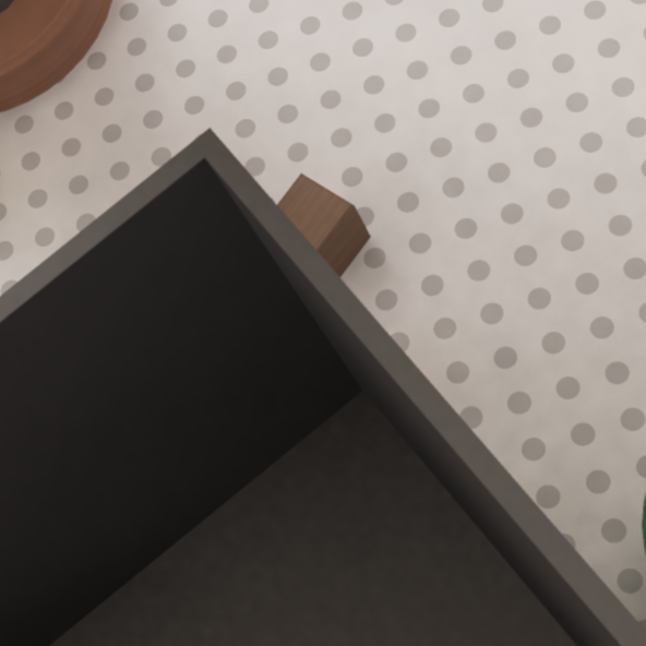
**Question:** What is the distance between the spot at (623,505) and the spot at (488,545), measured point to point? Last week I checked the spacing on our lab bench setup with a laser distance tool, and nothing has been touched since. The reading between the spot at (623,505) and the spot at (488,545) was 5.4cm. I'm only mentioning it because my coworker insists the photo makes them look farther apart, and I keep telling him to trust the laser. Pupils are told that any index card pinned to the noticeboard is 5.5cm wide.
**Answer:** 5.4cm

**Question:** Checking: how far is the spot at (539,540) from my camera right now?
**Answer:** 42.9cm

